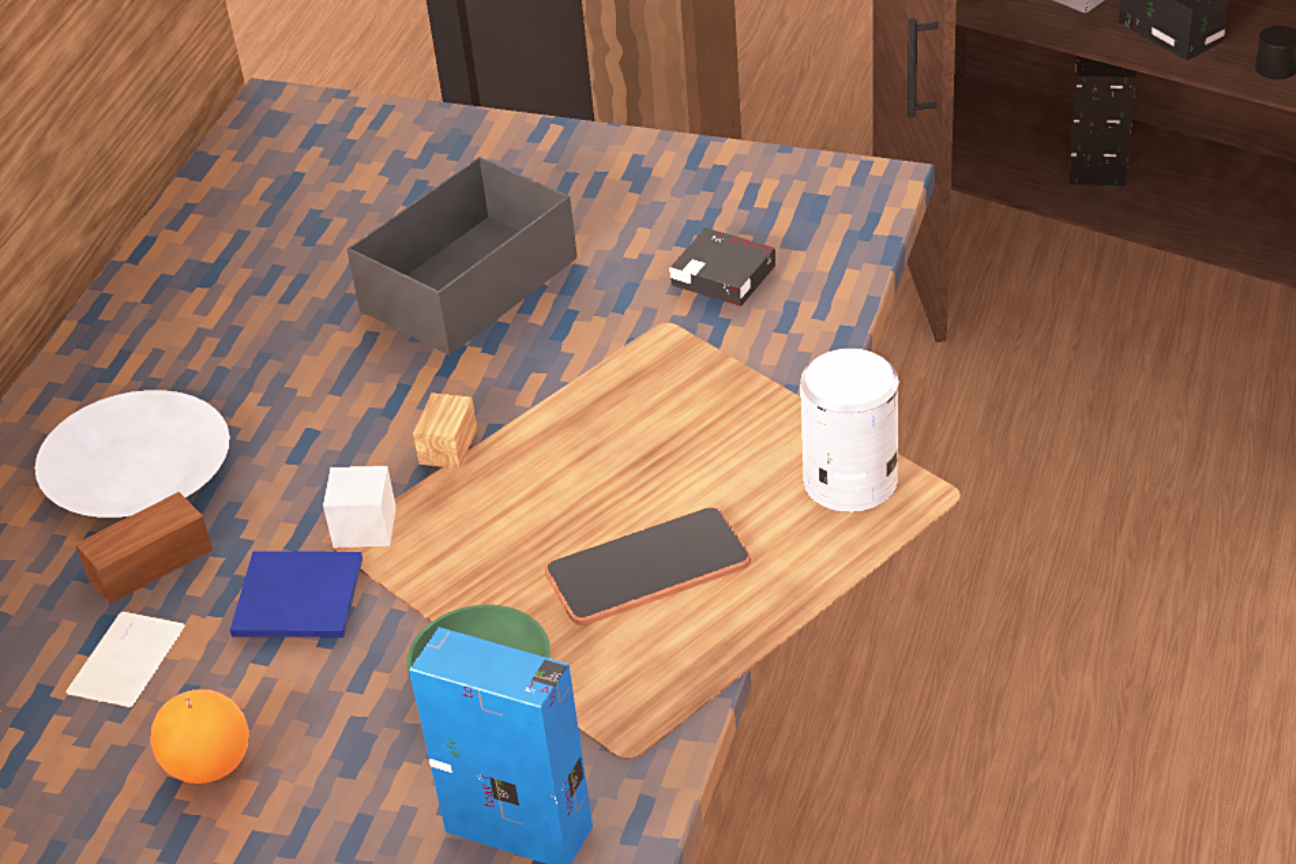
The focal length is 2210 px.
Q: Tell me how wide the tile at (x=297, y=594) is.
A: 0.09 meters
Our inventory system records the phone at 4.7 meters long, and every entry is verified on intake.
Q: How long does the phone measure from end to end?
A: I think there's been a mix-up: it looks like 0.14 meters, not 4.7 meters.
